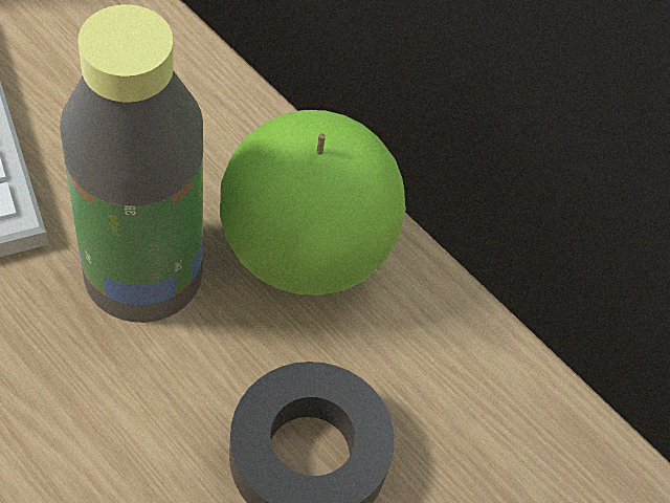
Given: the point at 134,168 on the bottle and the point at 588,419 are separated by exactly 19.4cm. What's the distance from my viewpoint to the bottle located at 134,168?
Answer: That's 36.8cm.
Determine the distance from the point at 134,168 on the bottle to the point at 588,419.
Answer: That's given as 19.4cm.
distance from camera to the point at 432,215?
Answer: It's 112.3cm away.
